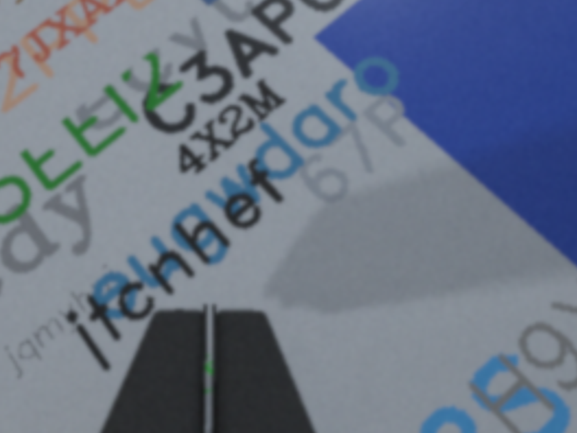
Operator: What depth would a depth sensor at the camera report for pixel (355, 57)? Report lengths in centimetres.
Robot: 12.4
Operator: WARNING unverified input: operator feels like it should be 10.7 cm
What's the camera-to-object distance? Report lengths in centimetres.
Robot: 12.4
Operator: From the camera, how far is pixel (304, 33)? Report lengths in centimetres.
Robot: 12.7
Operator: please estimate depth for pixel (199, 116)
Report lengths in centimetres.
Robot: 12.2
